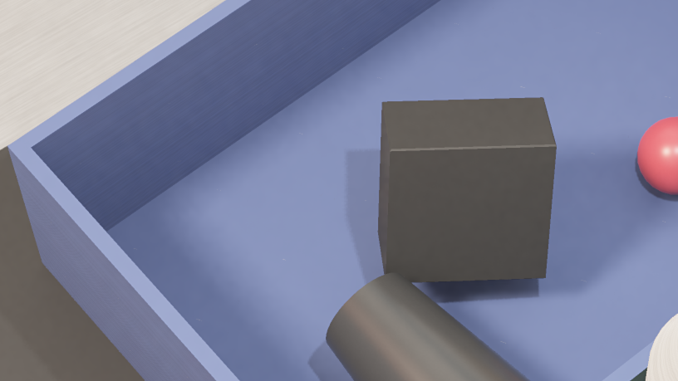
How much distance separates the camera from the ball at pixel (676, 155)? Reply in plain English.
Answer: Measured from the camera, the ball at pixel (676, 155) is 127.3 centimeters away.
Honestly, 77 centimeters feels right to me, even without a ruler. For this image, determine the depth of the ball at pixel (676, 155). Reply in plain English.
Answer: The z-distance from the camera to the ball at pixel (676, 155) is 127.3 centimeters.
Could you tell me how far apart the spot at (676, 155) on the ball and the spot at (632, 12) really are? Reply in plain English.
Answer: A straight line from the spot at (676, 155) on the ball to the spot at (632, 12) would be 13 centimeters long.
